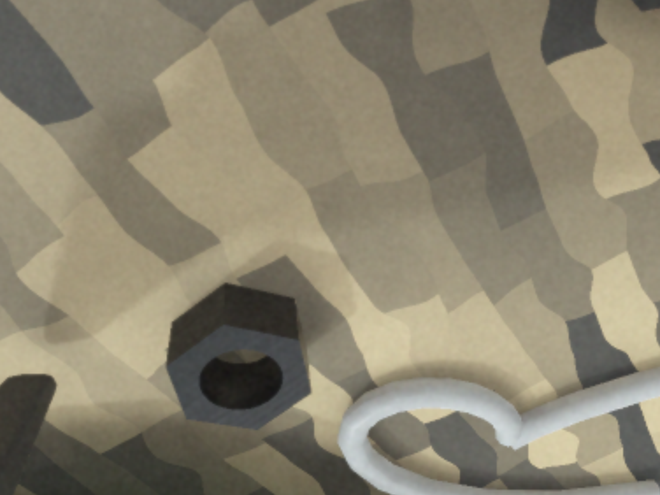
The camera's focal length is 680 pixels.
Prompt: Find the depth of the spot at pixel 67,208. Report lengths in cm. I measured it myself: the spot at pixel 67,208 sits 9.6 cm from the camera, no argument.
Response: 9.6 cm.

